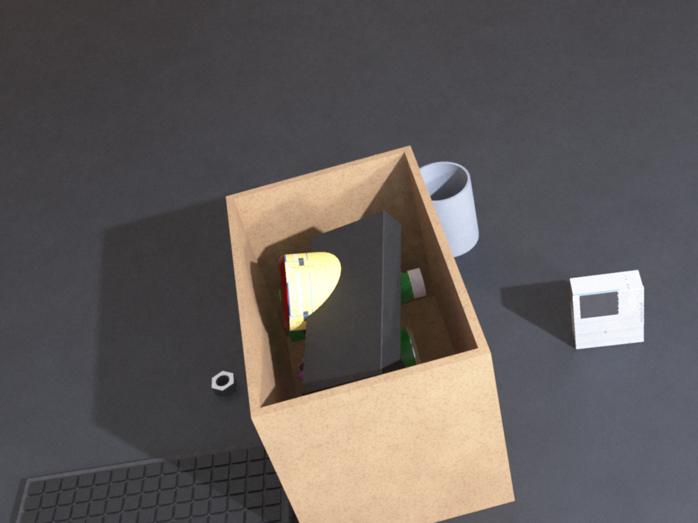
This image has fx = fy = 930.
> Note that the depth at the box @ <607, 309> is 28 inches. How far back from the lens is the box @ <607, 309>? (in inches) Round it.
28 inches
